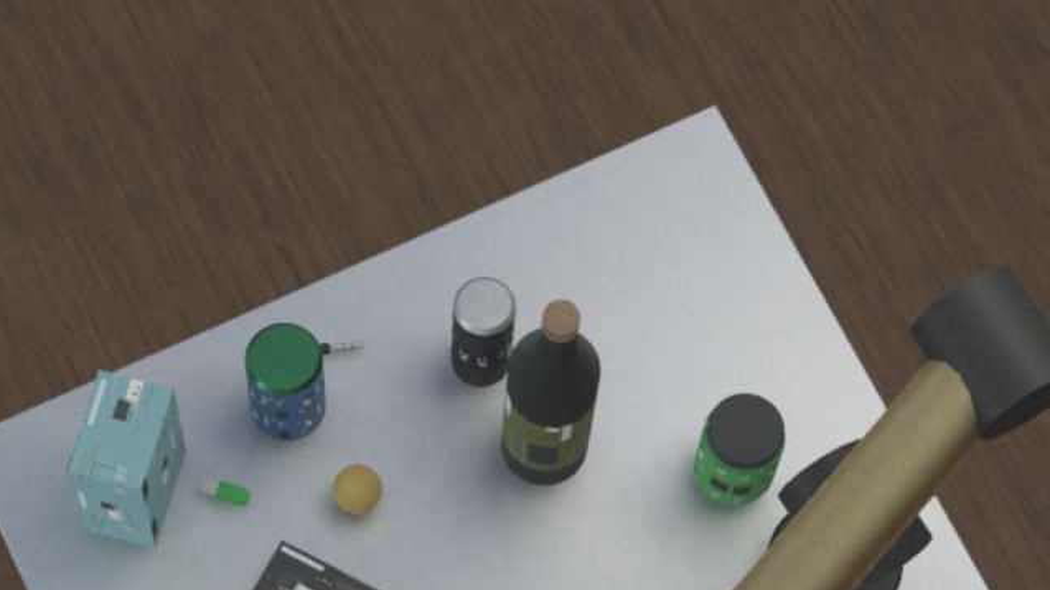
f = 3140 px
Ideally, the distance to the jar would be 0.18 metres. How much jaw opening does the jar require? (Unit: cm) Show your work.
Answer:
Distance ≈ 263.9 cm
Endpoints: (701, 438), (779, 460)
Size in pixels = √((779 − 701)² + (460 − 438)²) = 81 px
Real size = distance × size in pixels ÷ focal length = 263.9 × 81 ÷ 3140 = 6.8 cm
